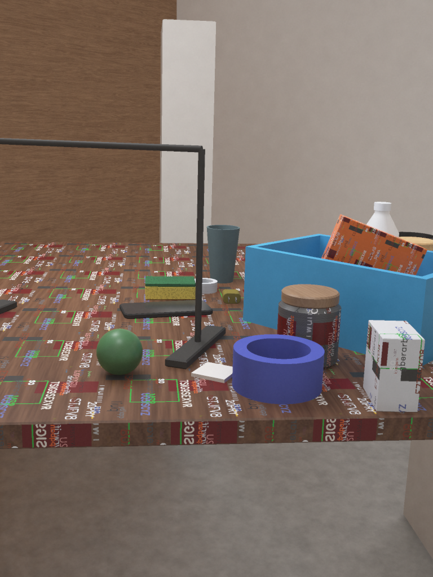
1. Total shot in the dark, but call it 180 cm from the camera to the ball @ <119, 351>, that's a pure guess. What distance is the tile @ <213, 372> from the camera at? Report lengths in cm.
82.9 cm.
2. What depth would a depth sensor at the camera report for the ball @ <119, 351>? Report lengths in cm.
79.6 cm.
